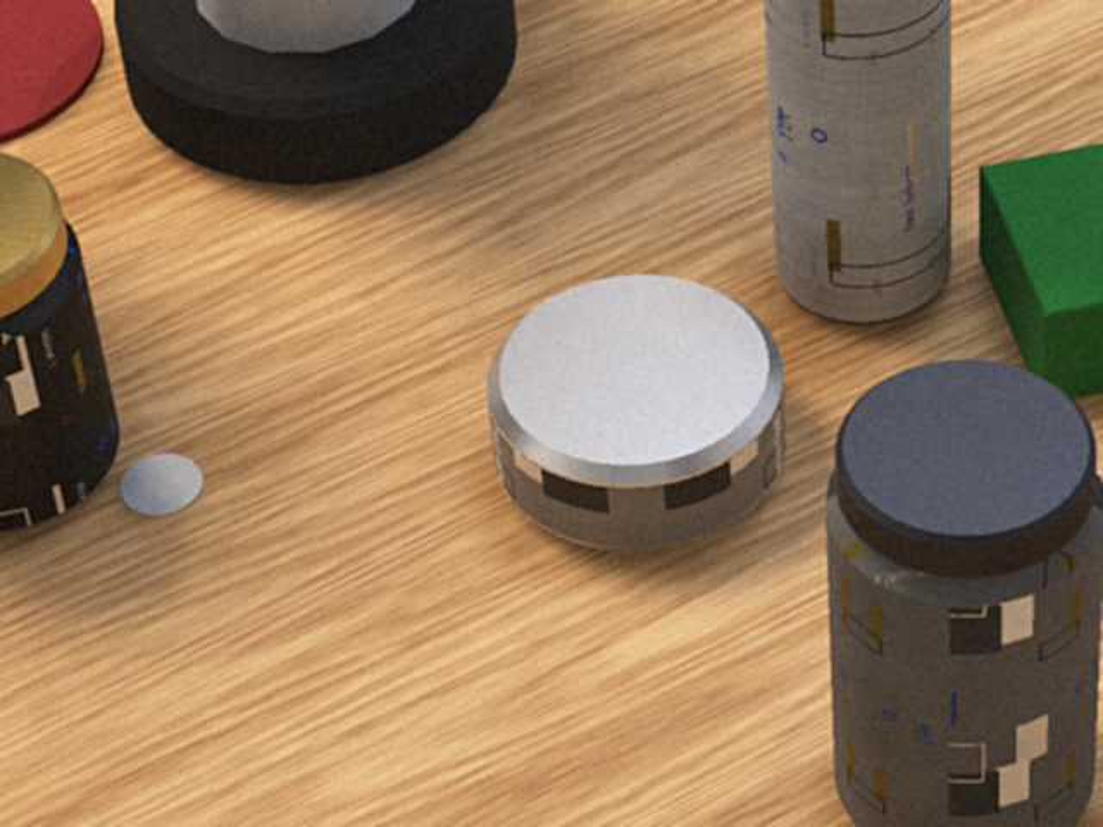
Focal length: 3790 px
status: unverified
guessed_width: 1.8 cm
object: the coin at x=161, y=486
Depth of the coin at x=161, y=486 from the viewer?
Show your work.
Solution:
Physical size ~ 2.4 cm
Edge pixels: (121, 494), (203, 477)
Size in pixels = sqrt((203 - 121)**2 + (494 - 477)**2) = 84 px
Distance = focal length * physical size / size in pixels = 3790 * 2.4 / 84 = 108.3 cm
